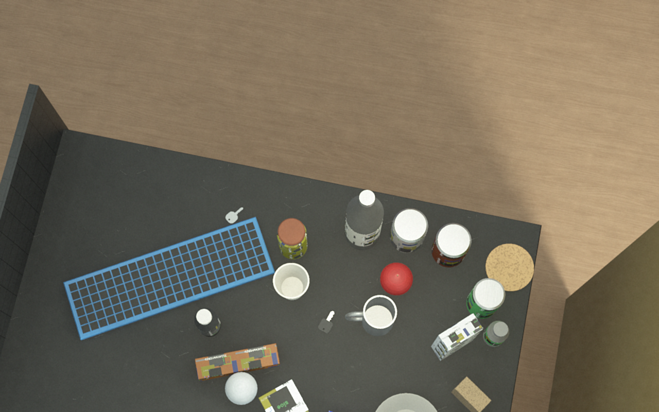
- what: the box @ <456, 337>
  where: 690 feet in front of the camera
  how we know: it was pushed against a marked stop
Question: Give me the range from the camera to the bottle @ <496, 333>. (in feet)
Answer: Around 7.7 feet

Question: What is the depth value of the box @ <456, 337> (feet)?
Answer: 690 feet can't be right. It looks like about 7.5 feet.

